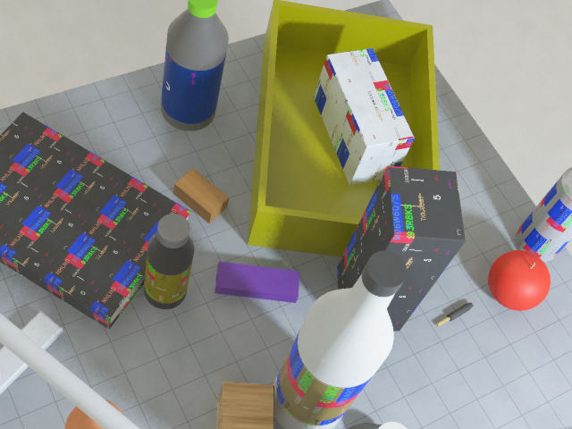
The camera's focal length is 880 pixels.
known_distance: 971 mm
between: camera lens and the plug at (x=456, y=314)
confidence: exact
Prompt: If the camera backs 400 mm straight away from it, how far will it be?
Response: 1371 mm

